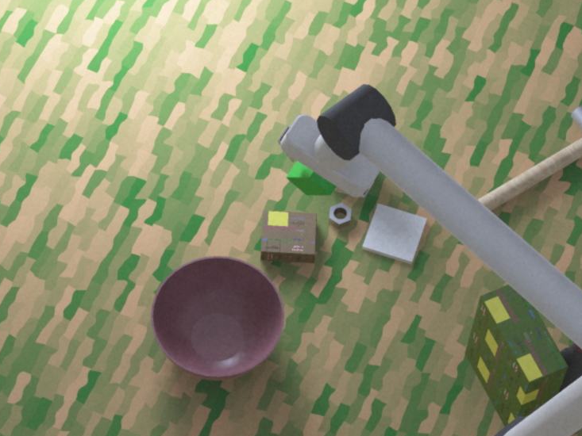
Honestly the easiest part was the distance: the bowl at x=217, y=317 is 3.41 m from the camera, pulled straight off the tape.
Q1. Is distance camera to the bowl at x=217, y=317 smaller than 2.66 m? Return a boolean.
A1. False

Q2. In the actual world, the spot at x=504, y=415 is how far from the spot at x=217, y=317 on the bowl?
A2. 0.49 m

